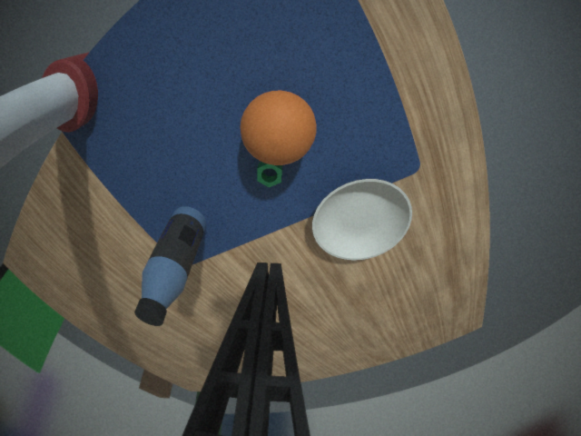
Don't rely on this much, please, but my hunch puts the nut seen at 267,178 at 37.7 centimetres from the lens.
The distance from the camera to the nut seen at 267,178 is 28.8 centimetres.
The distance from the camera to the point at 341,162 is 28.1 centimetres.
